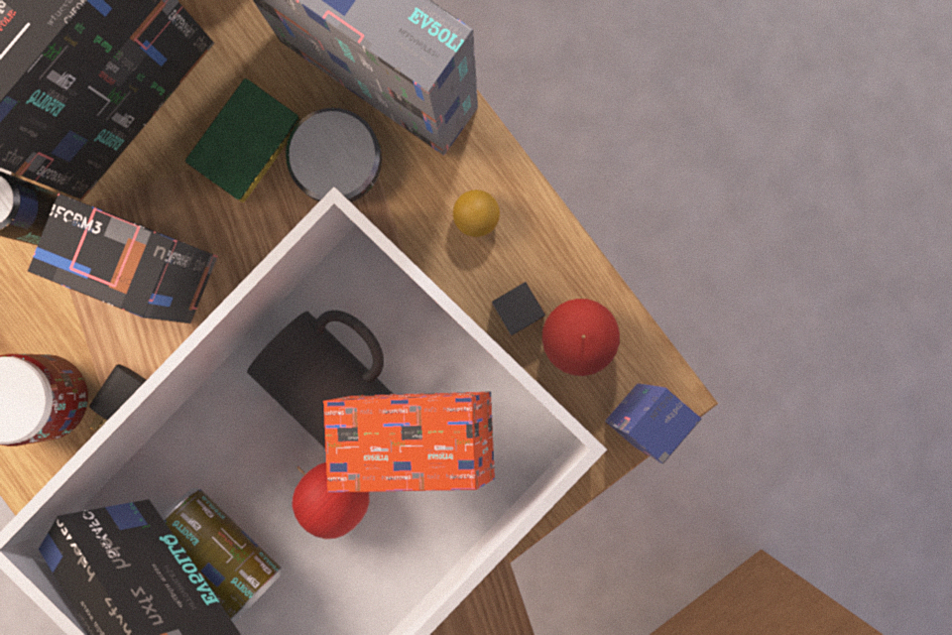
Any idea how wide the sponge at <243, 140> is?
Approximately 6.5 cm.
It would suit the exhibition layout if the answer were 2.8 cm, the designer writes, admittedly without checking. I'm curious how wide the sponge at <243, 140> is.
Approximately 6.5 cm.
